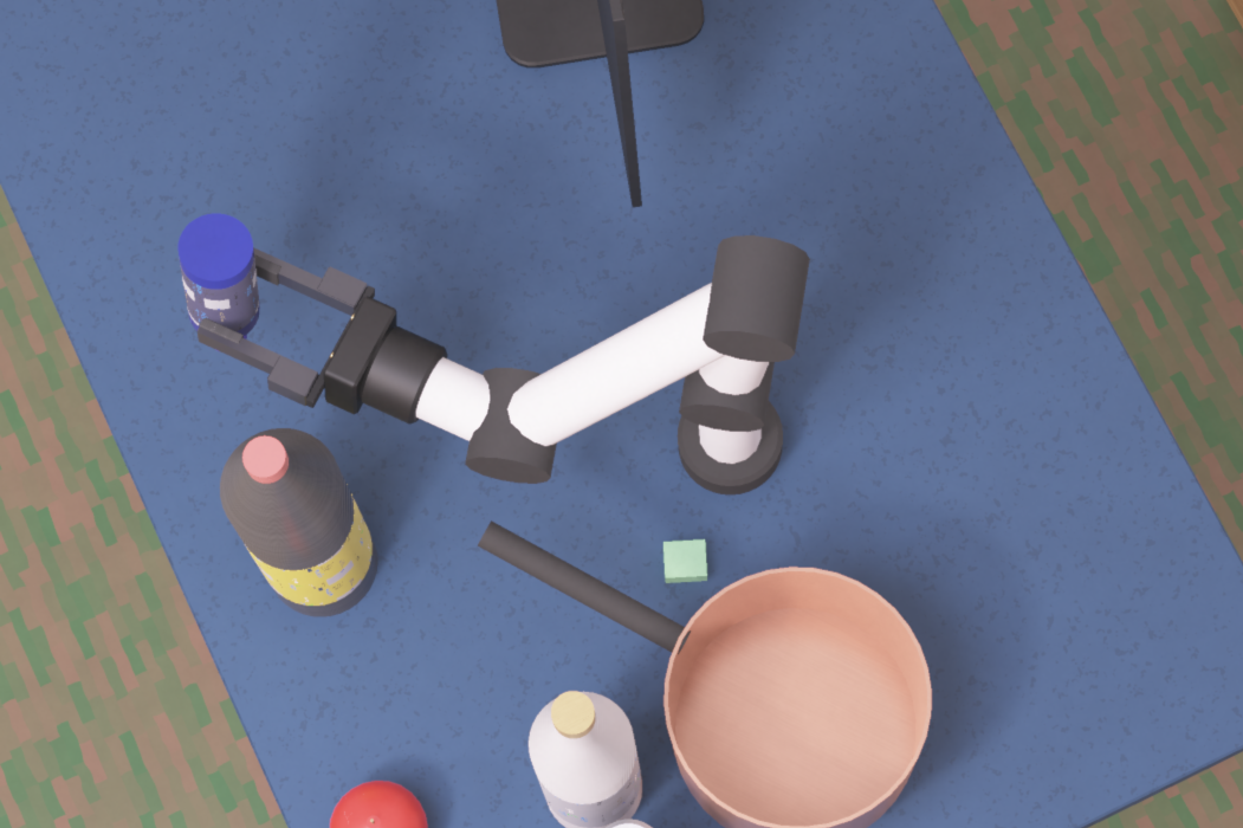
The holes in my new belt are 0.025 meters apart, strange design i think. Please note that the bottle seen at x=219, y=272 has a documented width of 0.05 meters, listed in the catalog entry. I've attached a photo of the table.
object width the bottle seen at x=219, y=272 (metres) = 0.05
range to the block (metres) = 2.37
